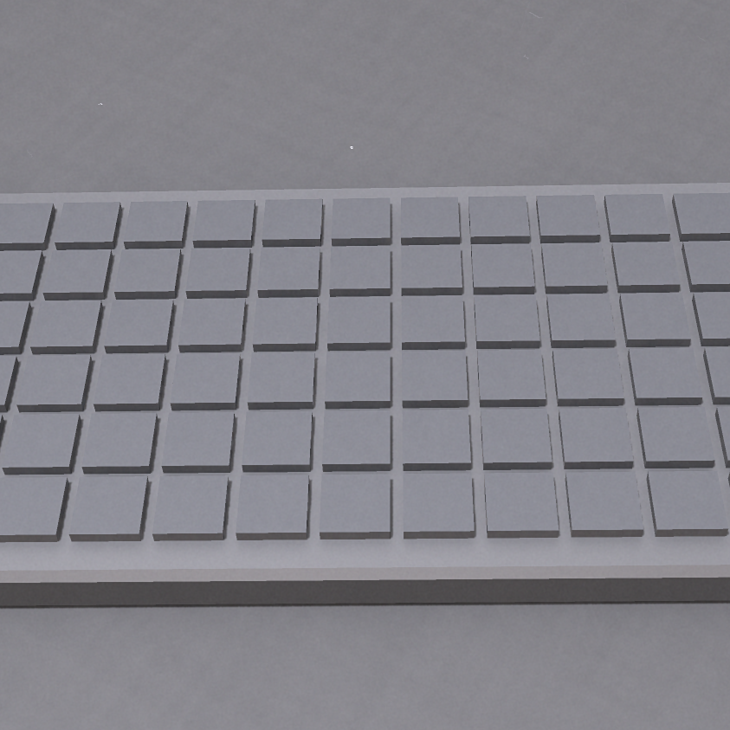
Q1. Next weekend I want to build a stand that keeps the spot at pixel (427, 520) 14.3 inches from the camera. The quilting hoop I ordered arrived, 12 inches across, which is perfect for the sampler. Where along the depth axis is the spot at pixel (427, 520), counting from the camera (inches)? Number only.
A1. 12.1

